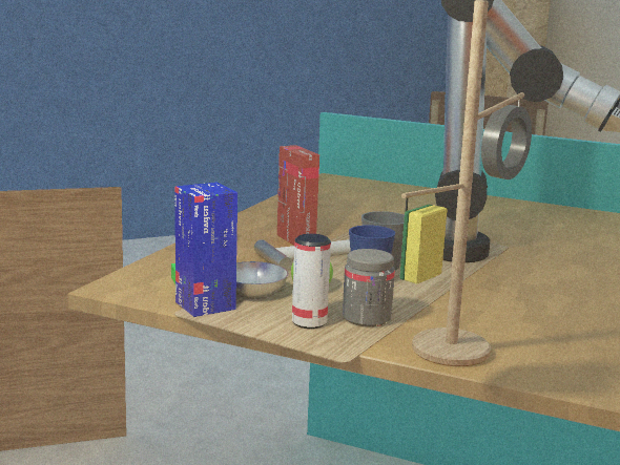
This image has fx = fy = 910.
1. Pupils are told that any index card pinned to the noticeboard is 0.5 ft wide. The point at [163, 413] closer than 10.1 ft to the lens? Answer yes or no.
yes
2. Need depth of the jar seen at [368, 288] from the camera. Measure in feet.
approximately 4.4 ft
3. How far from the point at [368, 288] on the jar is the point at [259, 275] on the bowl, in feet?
approximately 0.8 ft
